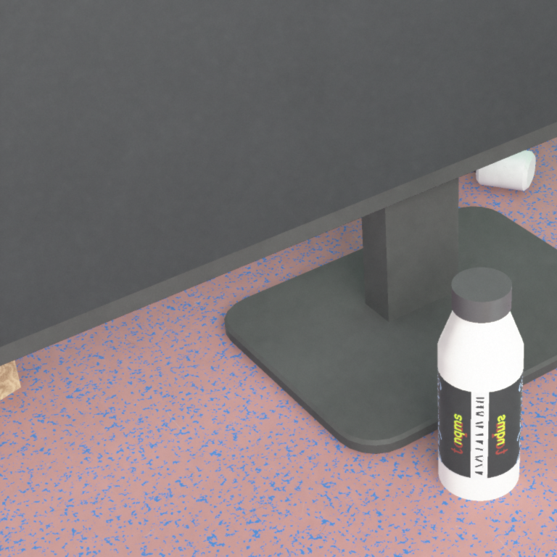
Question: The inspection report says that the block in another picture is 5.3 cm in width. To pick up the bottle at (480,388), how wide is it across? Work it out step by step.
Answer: Depth ≈ 70.9 cm
Edges: (438, 384), (522, 384)
Apparent span = 522 − 438 = 84 px
Focal length ≈ 1380 px
Real span = depth × apparent span / focal length = 70.9 × 84 / 1380 = 4.3 cm
